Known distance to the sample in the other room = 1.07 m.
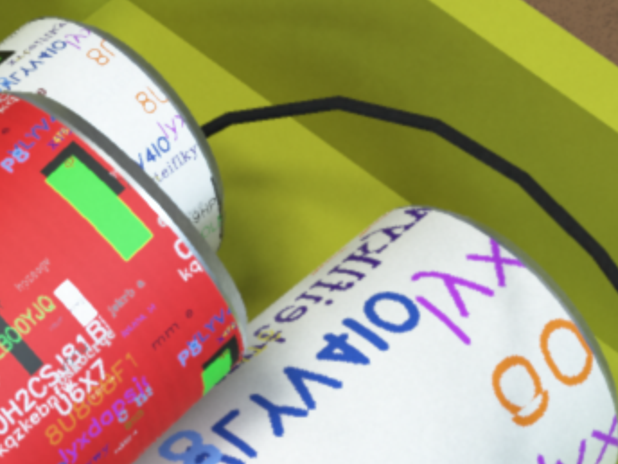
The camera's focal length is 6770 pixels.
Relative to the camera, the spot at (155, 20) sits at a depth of 1.56 m.
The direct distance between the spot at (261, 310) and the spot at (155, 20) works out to 0.09 m.
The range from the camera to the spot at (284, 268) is 1.51 m.
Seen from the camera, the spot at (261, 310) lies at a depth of 1.51 m.
